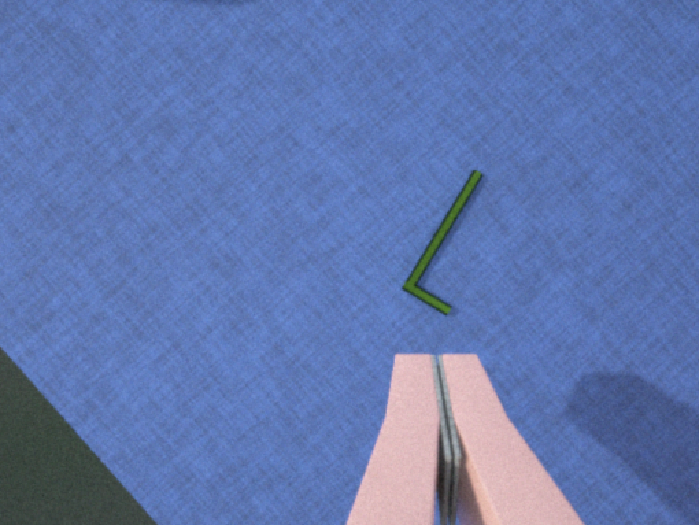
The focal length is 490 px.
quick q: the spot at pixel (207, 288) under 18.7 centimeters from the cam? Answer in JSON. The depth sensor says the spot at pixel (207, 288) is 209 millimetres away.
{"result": false}
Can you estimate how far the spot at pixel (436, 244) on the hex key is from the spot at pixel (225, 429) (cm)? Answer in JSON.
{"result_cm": 11.5}
